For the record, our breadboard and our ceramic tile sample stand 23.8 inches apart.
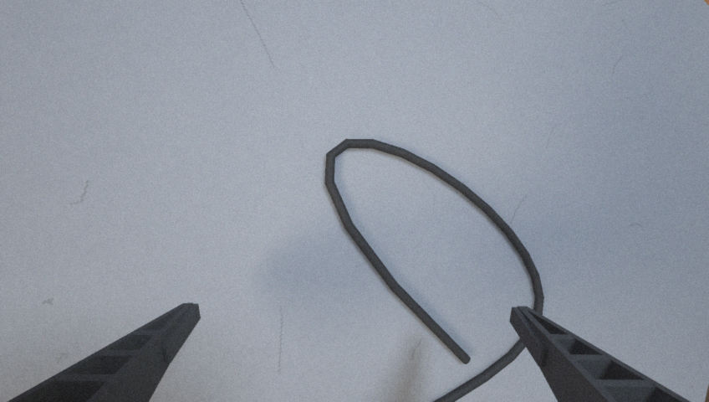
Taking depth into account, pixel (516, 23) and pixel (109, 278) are 9 inches apart.
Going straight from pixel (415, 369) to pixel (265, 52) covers 6.1 inches.
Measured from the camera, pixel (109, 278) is 5 inches away.
